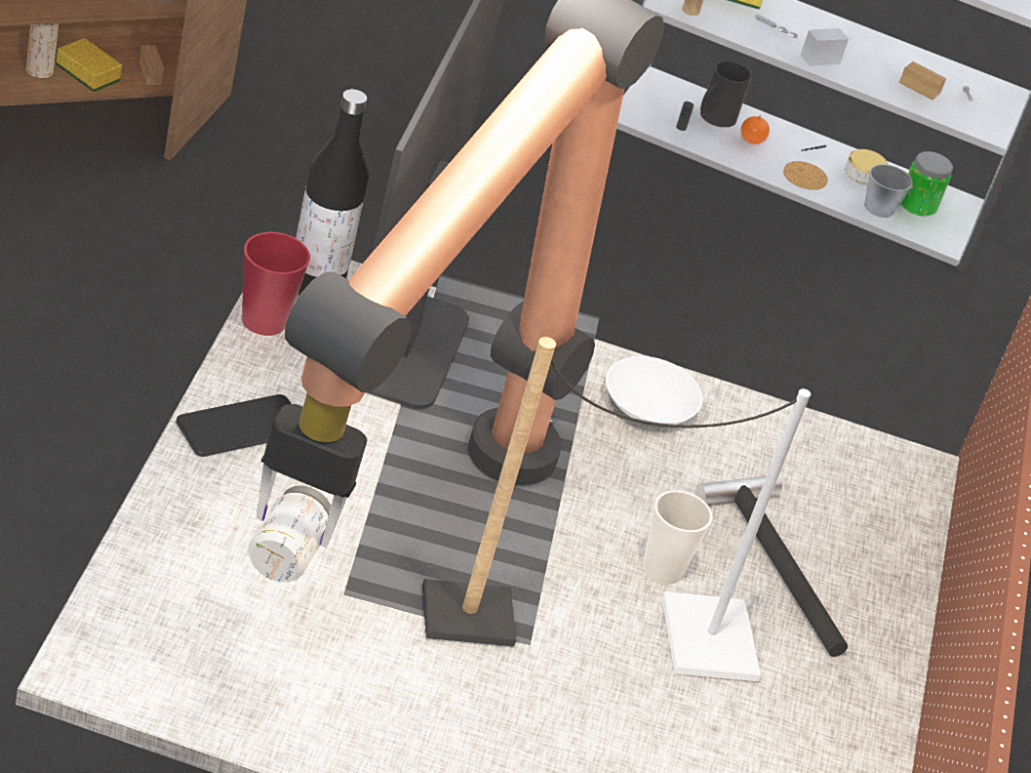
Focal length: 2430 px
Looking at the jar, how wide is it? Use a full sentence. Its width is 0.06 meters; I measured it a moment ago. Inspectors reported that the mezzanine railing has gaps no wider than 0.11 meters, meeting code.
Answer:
The jar has a width of 0.06 meters.
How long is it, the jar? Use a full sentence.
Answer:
The true length of the jar, not its pixel size, is 0.1 meters.
